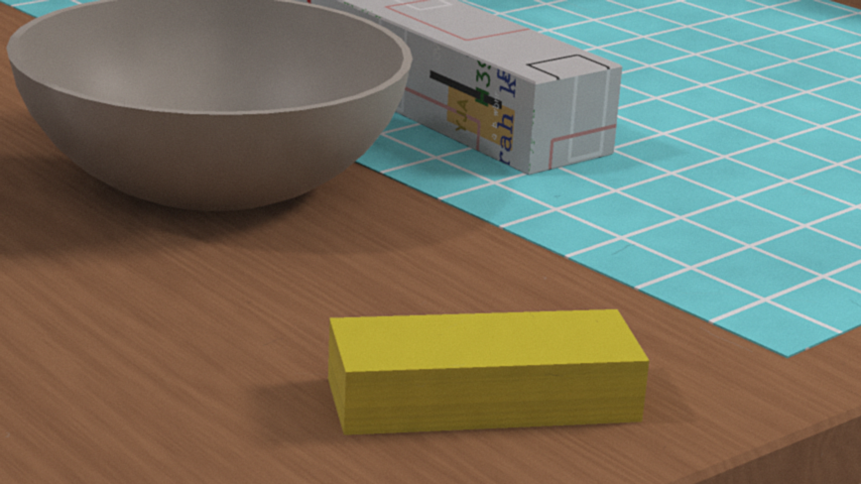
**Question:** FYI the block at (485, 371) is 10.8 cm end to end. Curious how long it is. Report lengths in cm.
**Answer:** 10.8

